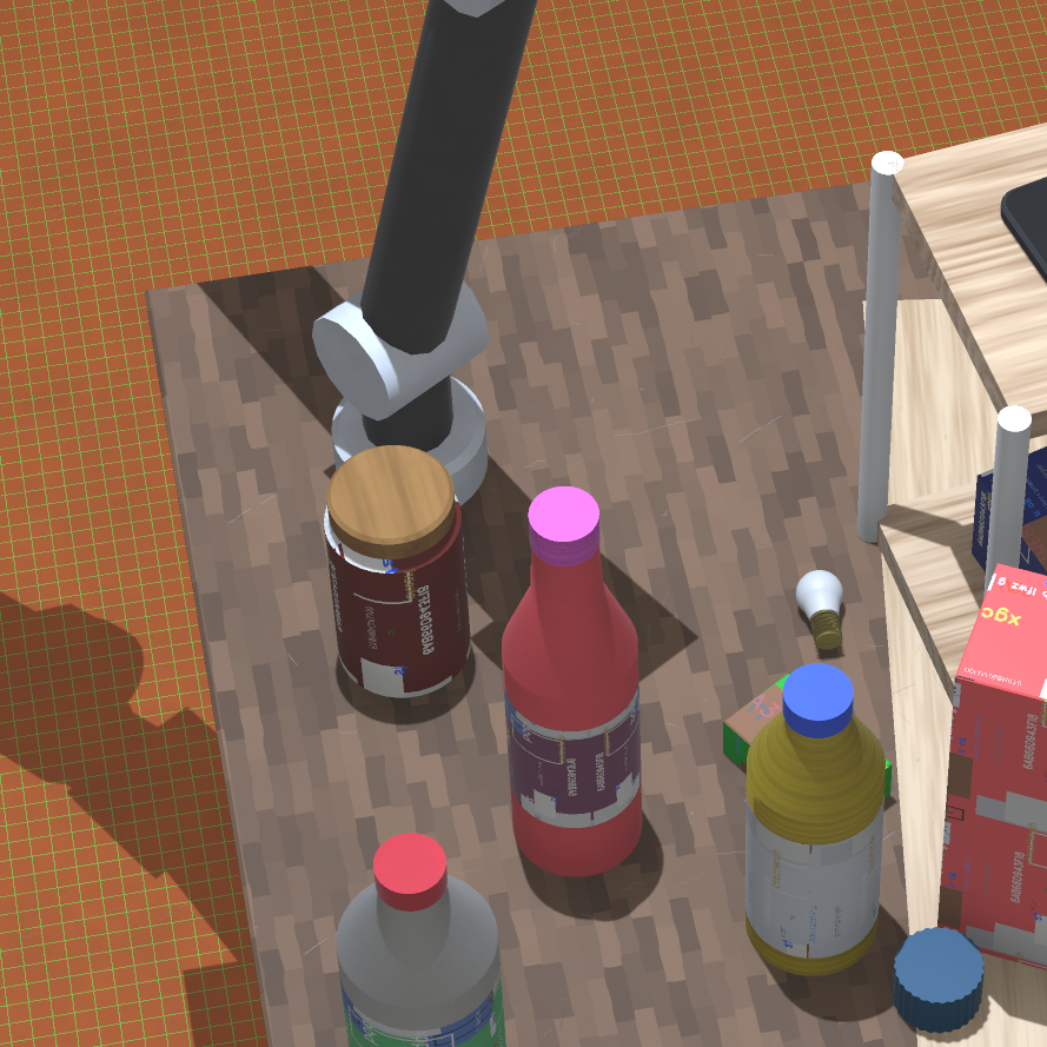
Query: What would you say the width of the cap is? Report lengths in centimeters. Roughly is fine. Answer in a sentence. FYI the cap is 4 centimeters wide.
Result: The width across the cap works out to 4 centimeters.
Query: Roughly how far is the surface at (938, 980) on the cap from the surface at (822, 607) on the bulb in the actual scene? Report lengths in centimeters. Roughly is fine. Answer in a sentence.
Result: The Euclidean distance from the surface at (938, 980) on the cap to the surface at (822, 607) on the bulb measures 22 centimeters.
